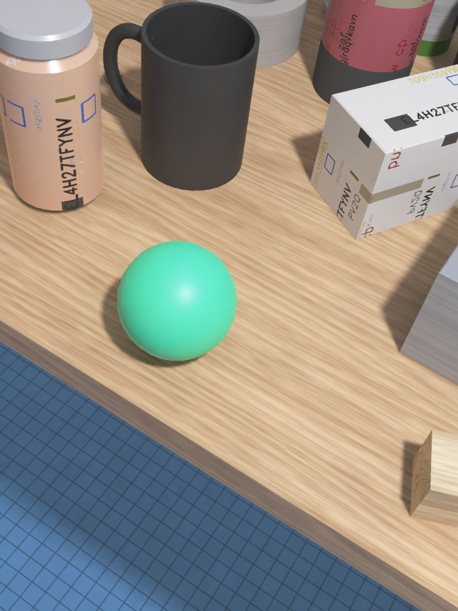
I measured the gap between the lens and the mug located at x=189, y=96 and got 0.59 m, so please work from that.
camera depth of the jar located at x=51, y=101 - 0.541 m
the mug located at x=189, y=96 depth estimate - 0.59 m
